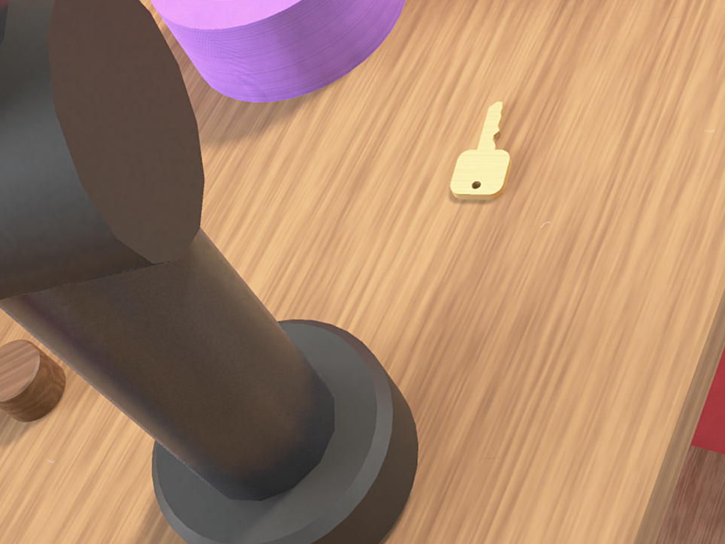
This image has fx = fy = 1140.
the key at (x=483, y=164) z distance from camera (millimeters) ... 450
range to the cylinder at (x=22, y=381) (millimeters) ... 451
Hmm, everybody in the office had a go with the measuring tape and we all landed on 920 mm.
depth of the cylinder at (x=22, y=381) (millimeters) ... 920
